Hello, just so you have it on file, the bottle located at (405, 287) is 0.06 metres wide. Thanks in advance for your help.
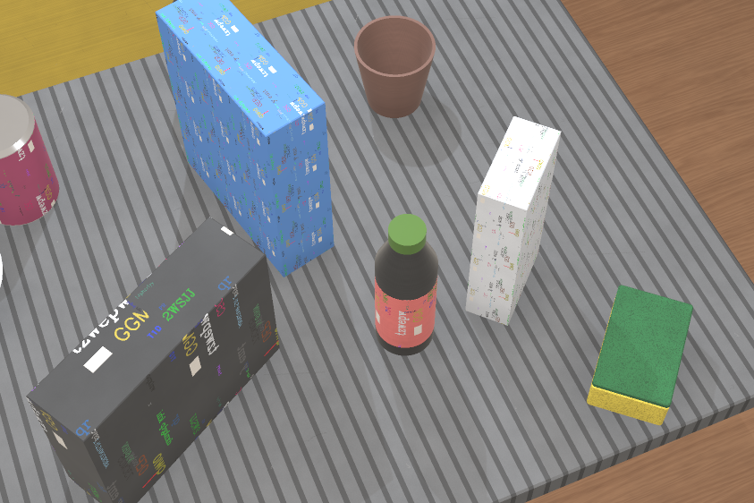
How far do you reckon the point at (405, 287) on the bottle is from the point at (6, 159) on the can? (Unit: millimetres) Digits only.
444
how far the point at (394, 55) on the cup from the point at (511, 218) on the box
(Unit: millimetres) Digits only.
393
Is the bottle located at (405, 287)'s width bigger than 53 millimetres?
yes
